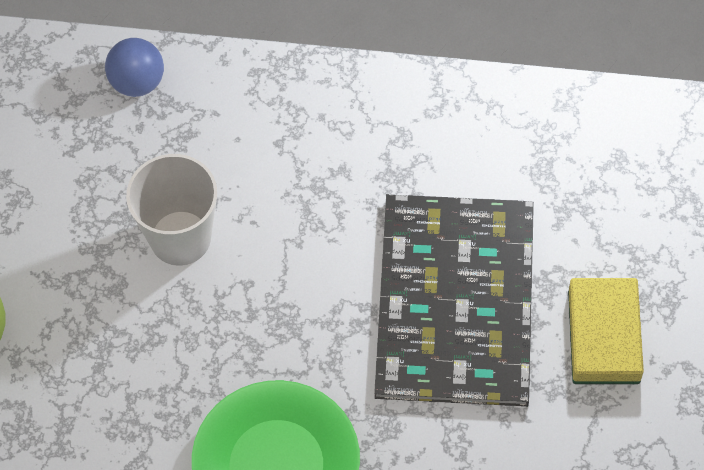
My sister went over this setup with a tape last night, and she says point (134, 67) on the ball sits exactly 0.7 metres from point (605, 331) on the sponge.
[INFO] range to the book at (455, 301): 2.57 metres
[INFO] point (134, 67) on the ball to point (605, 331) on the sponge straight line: 0.7 metres
